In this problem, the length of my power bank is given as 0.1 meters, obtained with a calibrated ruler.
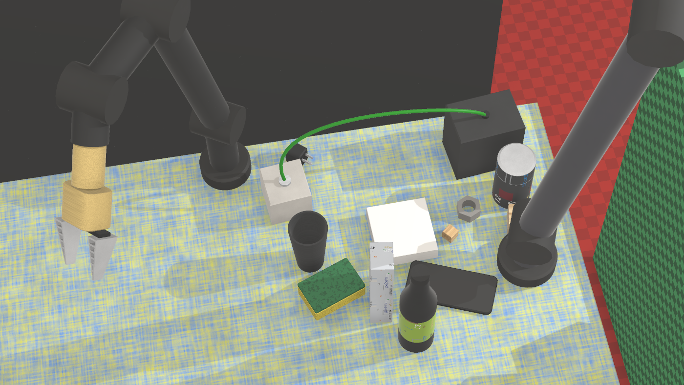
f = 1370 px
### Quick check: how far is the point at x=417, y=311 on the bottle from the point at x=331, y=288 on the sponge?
~0.2 meters

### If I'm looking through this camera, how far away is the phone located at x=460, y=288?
The depth is 2.33 meters.

